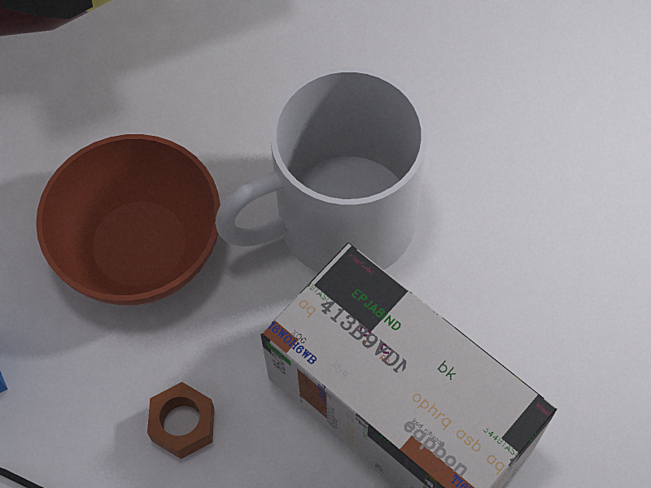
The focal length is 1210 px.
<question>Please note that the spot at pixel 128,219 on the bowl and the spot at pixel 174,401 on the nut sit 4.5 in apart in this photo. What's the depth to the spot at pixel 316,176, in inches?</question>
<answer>27.6 in</answer>
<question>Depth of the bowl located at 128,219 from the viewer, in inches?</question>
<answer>27.2 in</answer>
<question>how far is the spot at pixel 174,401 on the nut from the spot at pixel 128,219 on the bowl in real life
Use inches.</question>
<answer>4.5 in</answer>
